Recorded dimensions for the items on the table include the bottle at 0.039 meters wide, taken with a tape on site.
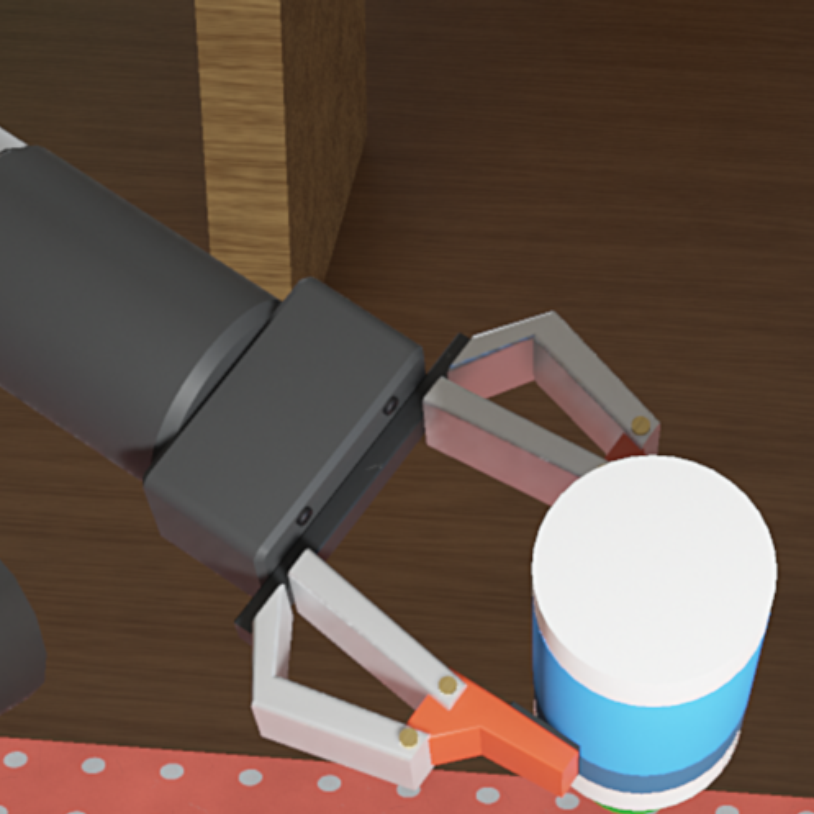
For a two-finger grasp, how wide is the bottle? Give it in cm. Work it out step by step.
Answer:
Real span = 3.9 cm (from the question)
There's nothing to calculate: the width is 3.9 cm.
